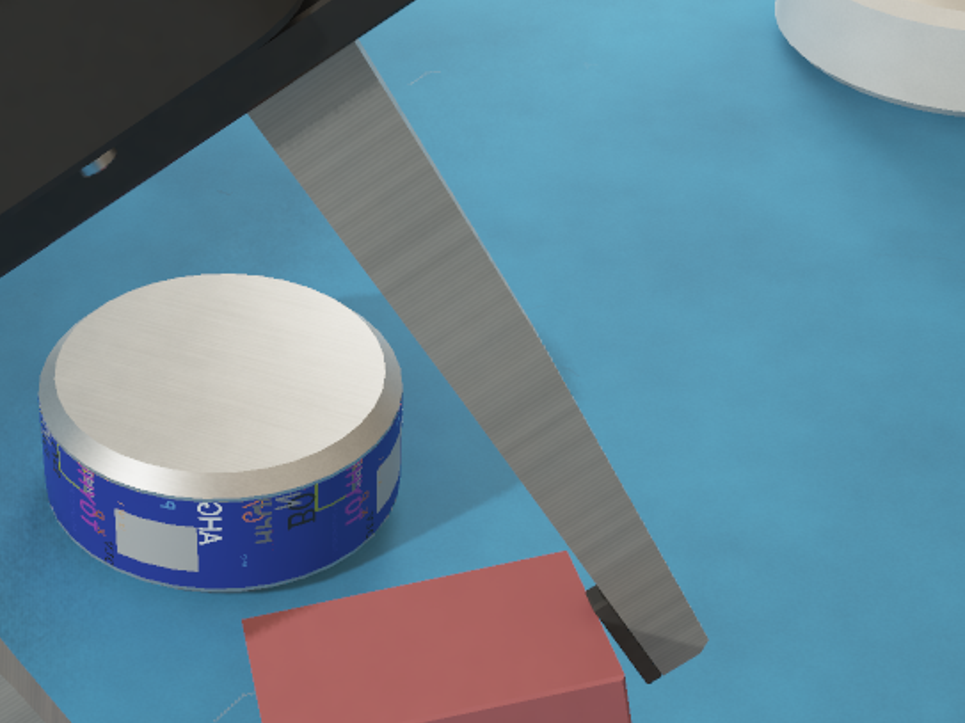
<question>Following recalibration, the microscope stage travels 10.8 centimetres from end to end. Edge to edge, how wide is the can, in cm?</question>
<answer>~8.2 centimetres.</answer>
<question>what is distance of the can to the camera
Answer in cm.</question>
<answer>~49.9 centimetres.</answer>
